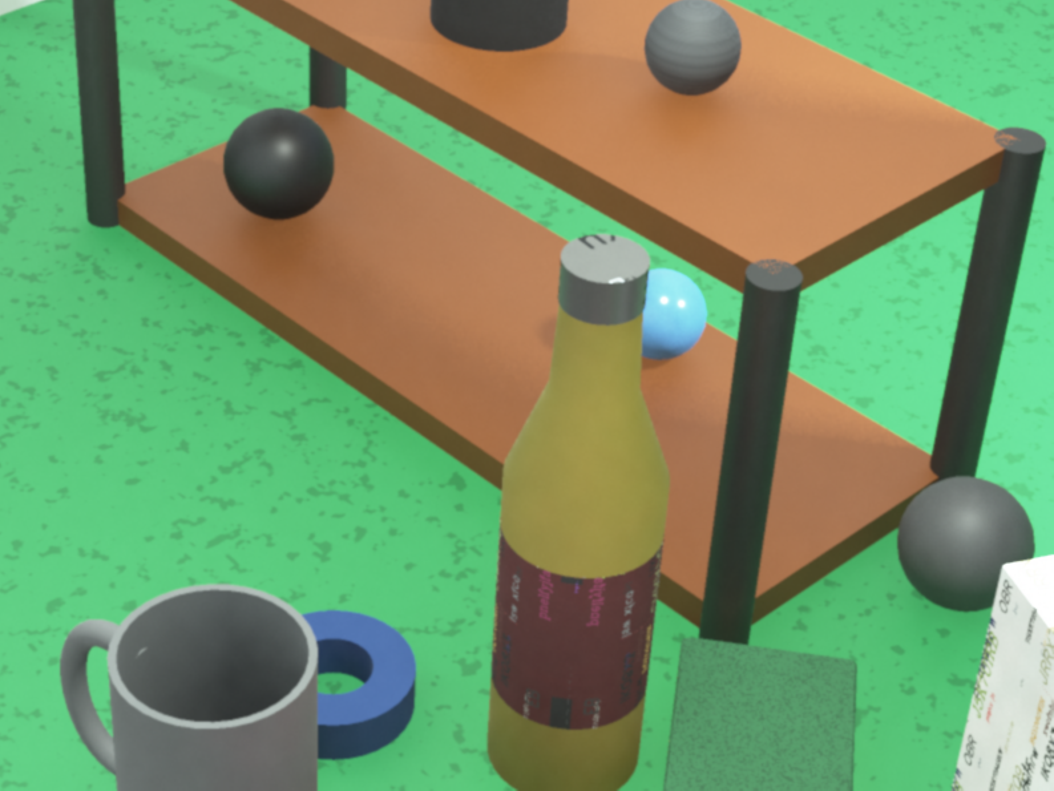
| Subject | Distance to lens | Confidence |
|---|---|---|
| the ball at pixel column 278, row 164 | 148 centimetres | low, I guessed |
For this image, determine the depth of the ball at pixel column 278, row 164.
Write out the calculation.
Real size ≈ 5.5 cm
Endpoints: (223, 163), (332, 163)
Size in the image = 332 - 223 = 109 px
Focal length ≈ 2330 px
Distance = focal length * real size / size in the image = 2330 * 5.5 / 109 = 117.6 cm
